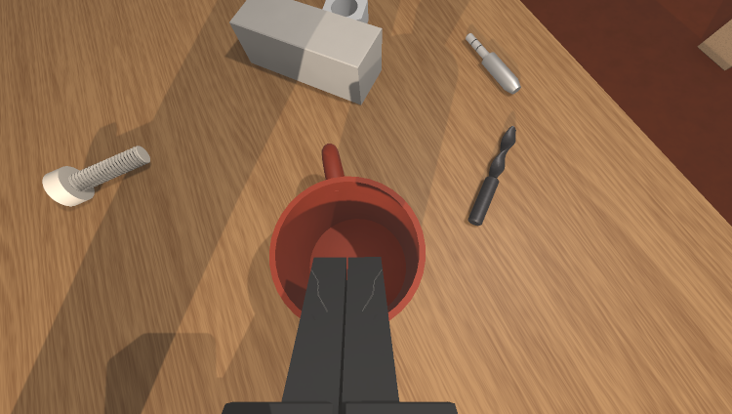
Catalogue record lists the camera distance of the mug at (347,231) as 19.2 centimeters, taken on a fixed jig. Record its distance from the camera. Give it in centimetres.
19.2 centimeters
